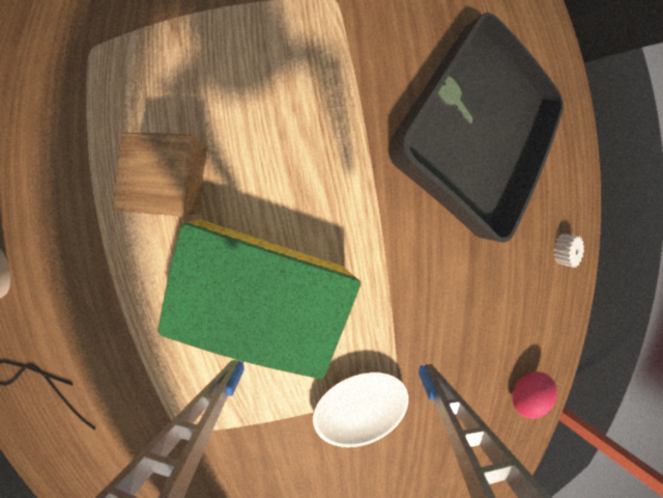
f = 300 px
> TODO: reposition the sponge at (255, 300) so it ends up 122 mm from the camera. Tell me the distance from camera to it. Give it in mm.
163 mm.
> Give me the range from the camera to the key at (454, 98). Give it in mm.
203 mm.
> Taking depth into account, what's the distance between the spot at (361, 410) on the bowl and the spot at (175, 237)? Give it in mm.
205 mm.
